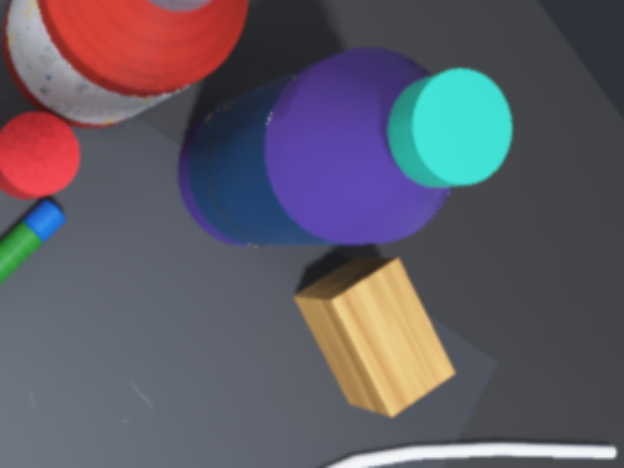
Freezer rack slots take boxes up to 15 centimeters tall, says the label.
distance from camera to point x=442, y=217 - 45 centimeters
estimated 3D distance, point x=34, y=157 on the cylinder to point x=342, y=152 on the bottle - 12 centimeters
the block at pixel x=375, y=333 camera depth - 40 centimeters
